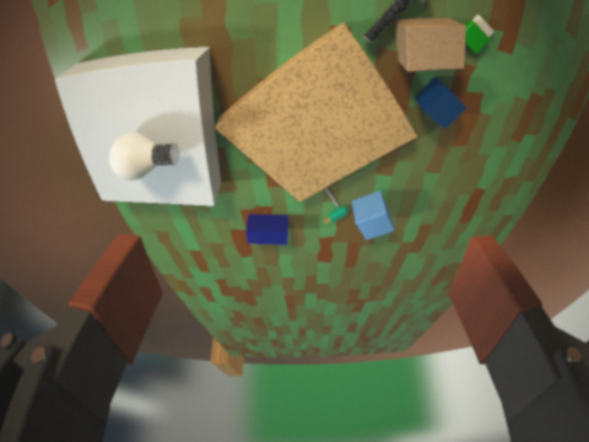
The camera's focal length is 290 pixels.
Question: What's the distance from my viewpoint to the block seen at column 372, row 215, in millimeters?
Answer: 423

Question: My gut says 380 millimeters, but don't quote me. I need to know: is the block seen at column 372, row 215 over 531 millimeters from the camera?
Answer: No

